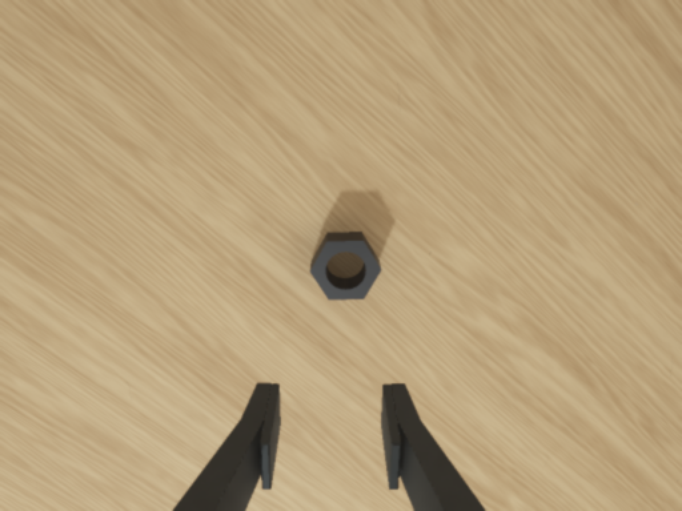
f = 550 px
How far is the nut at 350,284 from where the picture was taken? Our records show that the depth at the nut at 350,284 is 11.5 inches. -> According to the information above, 11.5 inches.
